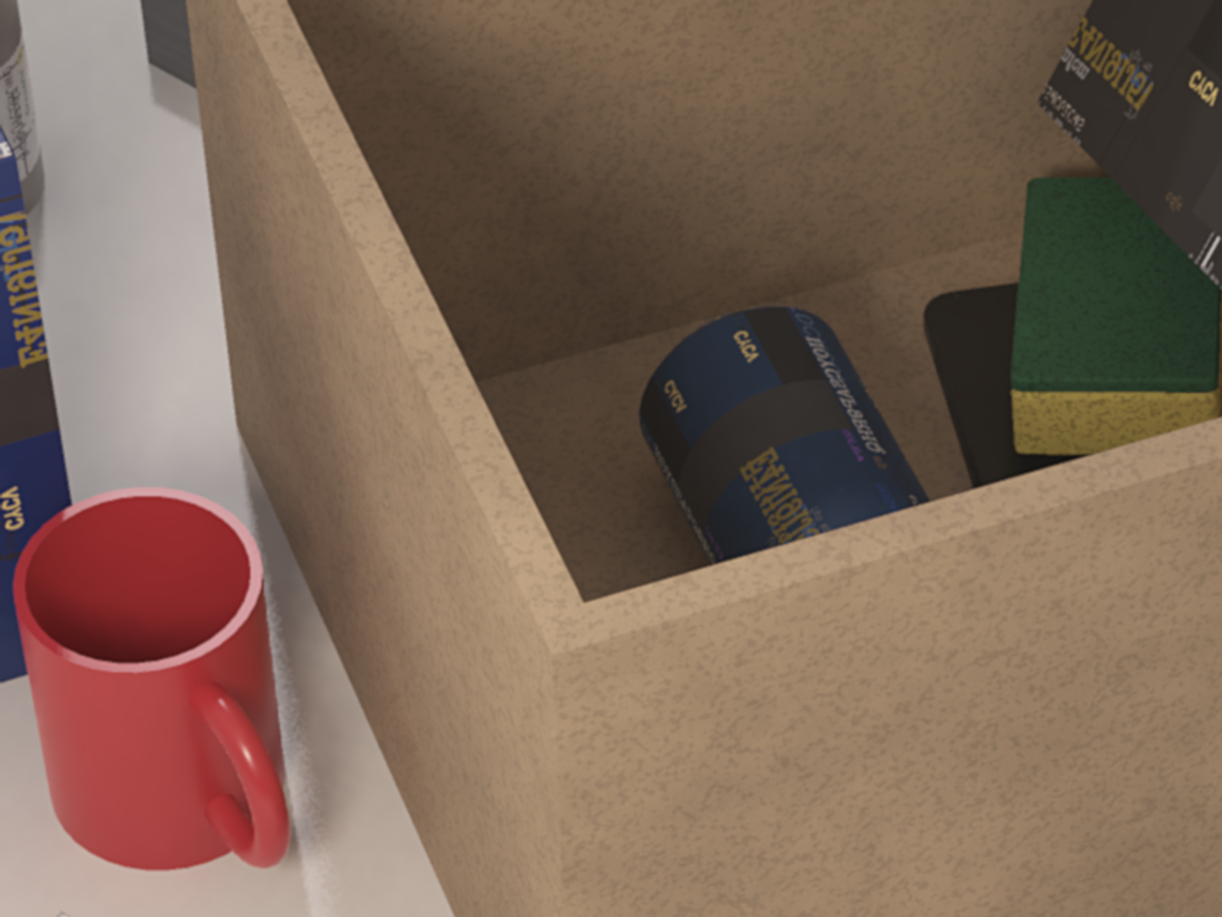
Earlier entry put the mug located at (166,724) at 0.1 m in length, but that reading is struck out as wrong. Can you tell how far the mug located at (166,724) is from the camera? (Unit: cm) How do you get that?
Real size ~ 10.8 cm
Edge pixels: (127, 488), (171, 869)
Size in the image = sqrt((171 - 127)**2 + (869 - 488)**2) = 384 px
Focal length ~ 4510 px
Depth = focal length * real size / size in the image = 4510 * 10.8 / 384 = 126.8 cm
